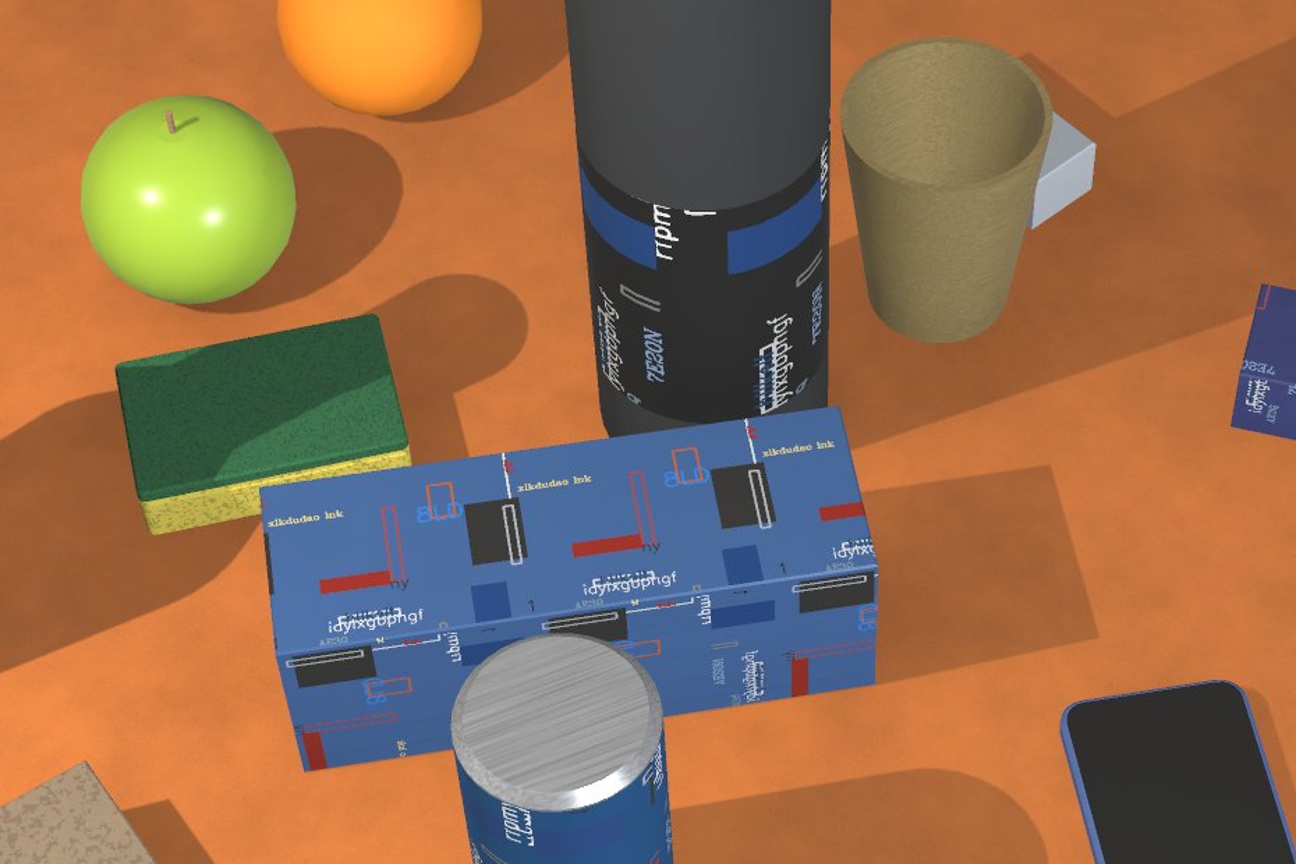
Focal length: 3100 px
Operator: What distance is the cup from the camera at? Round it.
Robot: 121 centimetres
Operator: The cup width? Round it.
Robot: 7 centimetres
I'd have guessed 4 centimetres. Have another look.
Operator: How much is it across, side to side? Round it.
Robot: 7 centimetres
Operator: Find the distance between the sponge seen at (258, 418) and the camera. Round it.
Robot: 115 centimetres
